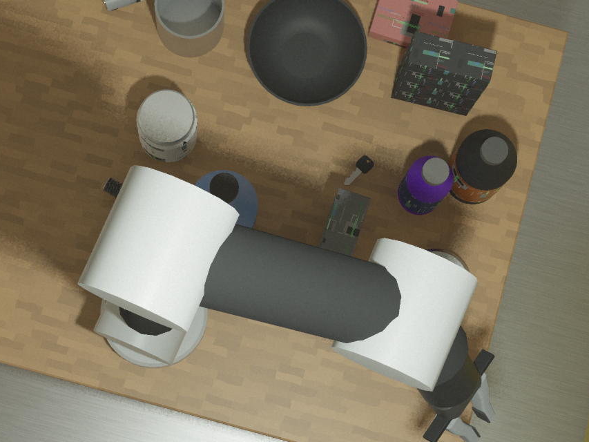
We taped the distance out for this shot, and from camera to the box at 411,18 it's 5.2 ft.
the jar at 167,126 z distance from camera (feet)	4.9
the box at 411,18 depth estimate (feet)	5.2
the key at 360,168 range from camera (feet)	5.2
